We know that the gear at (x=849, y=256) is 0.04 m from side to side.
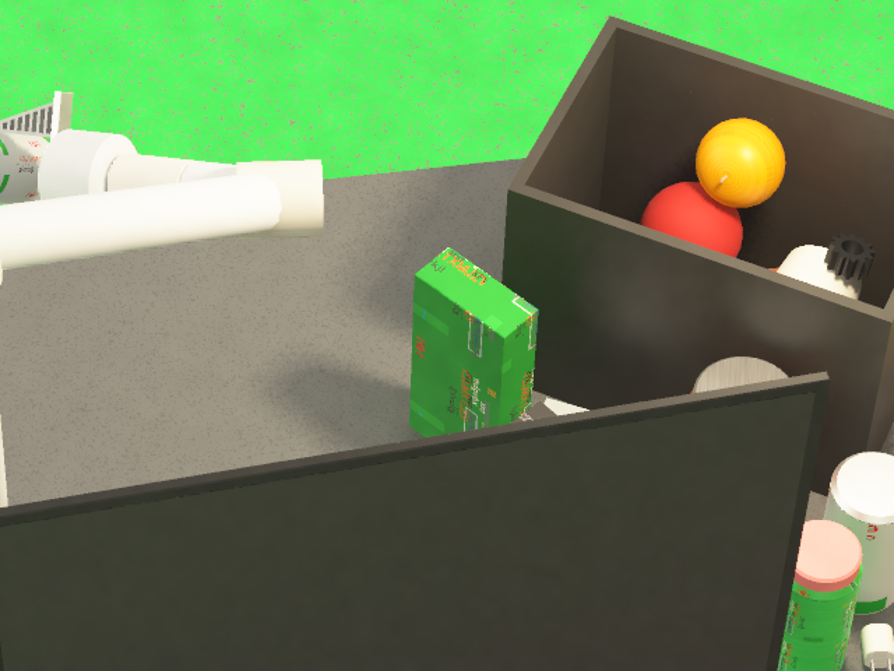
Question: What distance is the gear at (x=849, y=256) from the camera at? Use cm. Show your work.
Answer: True span = 4.0 cm, as given
Endpoints: (827, 249), (871, 263)
Span in pixels = √((871 − 827)² + (263 − 249)²) = 46 px
Focal length ≈ 3410 px
Depth = focal length × true span / span in pixels = 3410 × 4.0 / 46 = 296.5 cm
